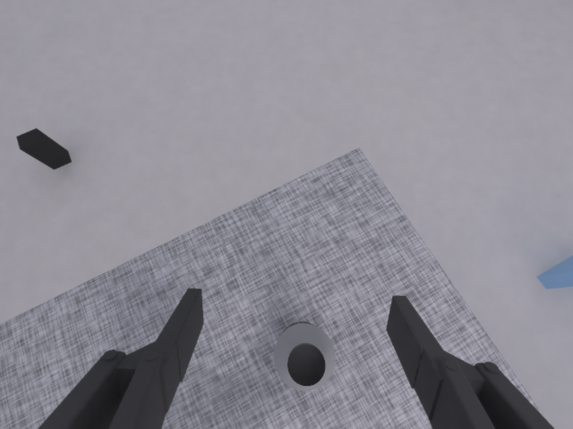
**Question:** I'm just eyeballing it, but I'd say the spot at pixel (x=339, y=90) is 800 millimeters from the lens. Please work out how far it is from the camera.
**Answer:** Looks like 1601 millimeters.

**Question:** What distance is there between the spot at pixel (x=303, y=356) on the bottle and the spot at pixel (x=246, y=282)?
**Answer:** 198 millimeters

